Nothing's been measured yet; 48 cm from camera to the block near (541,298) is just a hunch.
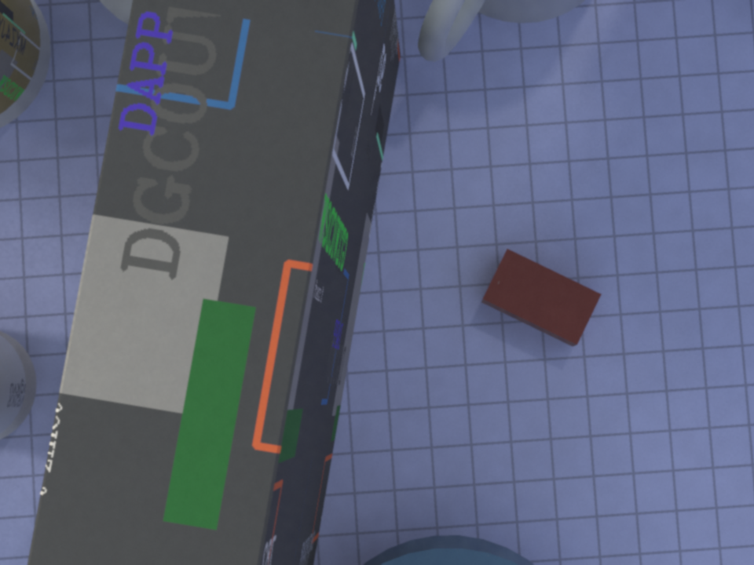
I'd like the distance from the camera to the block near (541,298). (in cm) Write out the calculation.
Real size ≈ 4.0 cm
Edges: (494, 275), (588, 320)
Size in the image = sqrt((588 - 494)^2 + (320 - 275)^2) = 104 px
Focal length ≈ 1410 px
Distance from the camera = focal length * real size / size in the image = 1410 * 4.0 / 104 = 54.2 cm
